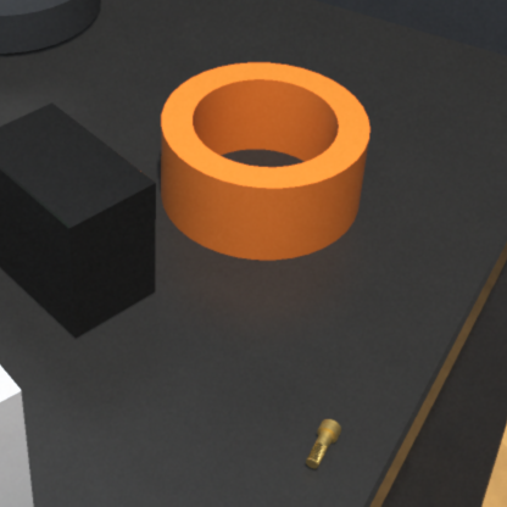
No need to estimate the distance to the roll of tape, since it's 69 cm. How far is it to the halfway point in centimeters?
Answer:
That comes to 34.5 cm.
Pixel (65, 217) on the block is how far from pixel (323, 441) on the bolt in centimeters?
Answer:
I get 17.4 cm.
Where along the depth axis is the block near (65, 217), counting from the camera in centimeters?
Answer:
It's 62.2 cm away.
